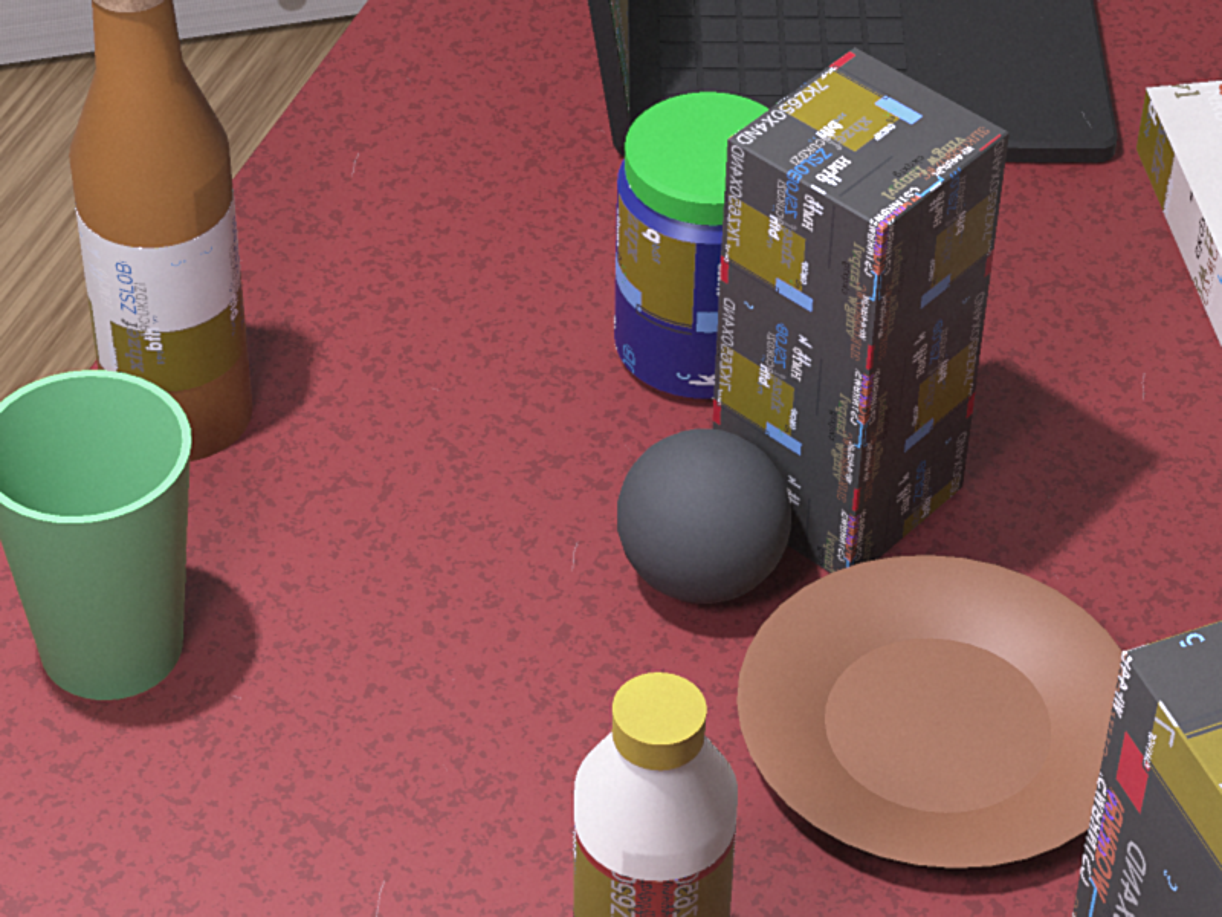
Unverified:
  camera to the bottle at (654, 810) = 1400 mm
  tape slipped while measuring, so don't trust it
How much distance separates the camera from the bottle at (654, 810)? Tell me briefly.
Maybe 1040 mm.
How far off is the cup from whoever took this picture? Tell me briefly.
About 1146 mm from the camera.
